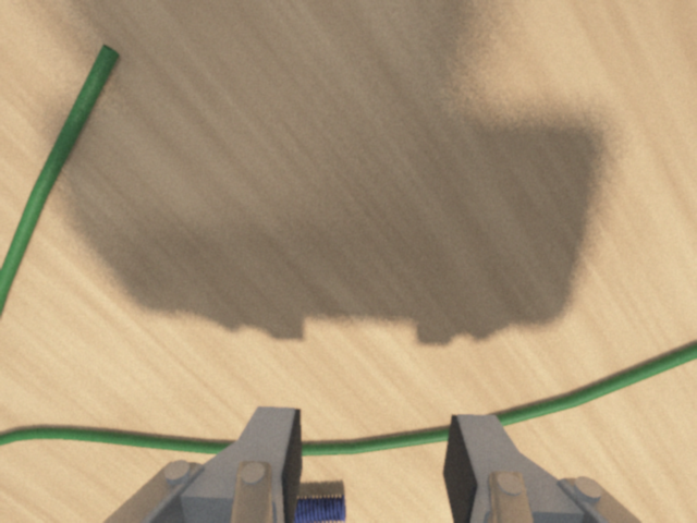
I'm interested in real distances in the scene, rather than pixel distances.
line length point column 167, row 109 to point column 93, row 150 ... 2.8 cm
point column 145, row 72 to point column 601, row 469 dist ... 21.6 cm
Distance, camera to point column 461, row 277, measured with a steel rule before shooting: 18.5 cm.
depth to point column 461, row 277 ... 18.5 cm
